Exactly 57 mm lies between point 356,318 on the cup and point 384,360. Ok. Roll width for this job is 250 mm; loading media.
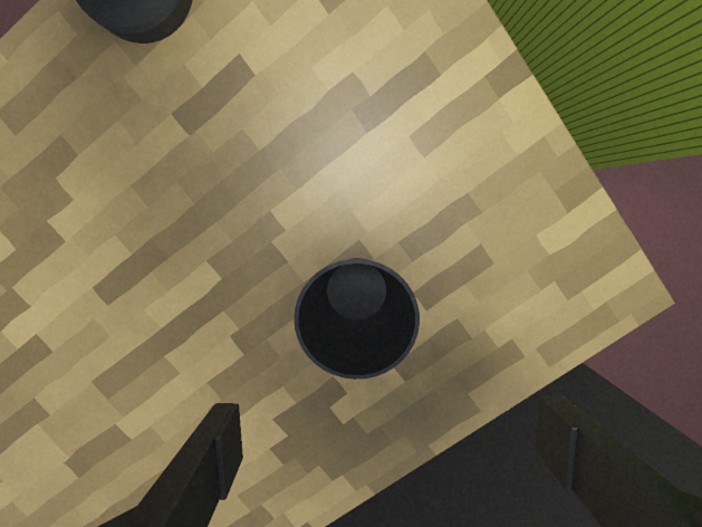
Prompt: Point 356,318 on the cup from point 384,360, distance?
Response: 57 mm

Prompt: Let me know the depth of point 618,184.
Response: approx. 922 mm

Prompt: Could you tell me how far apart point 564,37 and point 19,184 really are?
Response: approx. 614 mm

